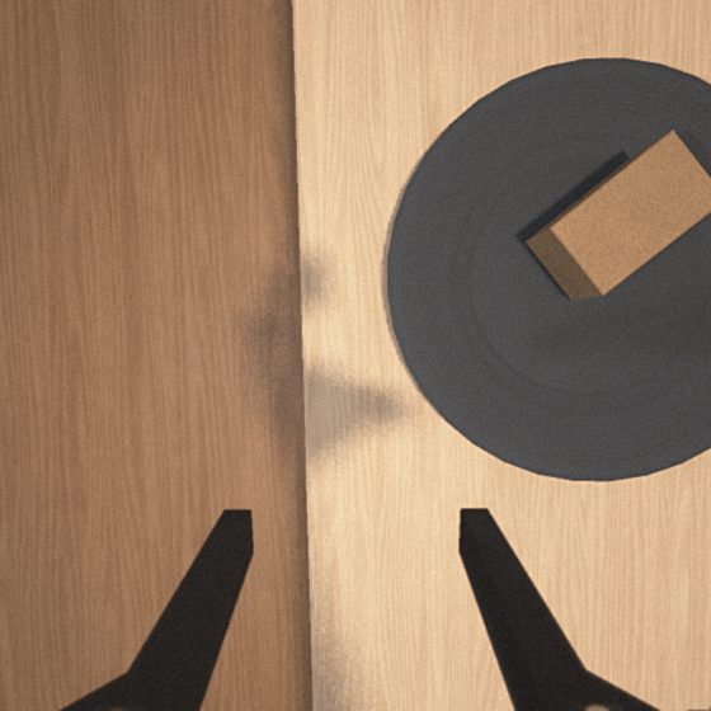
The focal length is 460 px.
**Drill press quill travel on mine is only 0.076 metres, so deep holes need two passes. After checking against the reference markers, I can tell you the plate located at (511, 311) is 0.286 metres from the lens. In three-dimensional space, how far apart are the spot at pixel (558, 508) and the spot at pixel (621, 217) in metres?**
approx. 0.178 metres

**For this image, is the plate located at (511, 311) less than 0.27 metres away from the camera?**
no

